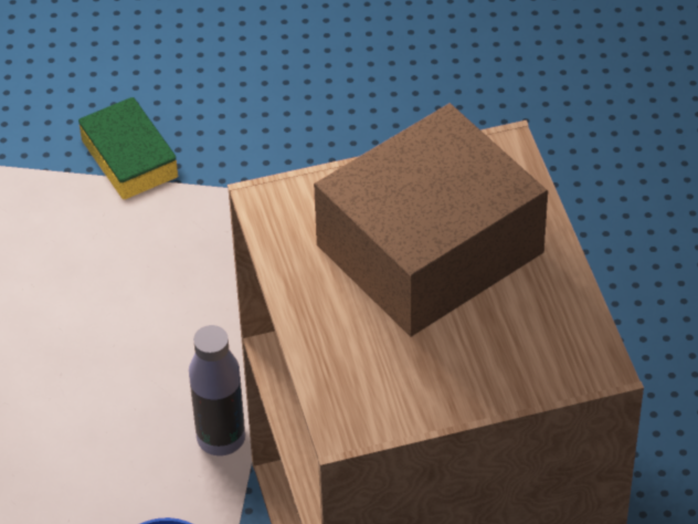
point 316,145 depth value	245cm
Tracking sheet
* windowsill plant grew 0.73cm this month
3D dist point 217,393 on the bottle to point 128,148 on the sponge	37cm
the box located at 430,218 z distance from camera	179cm
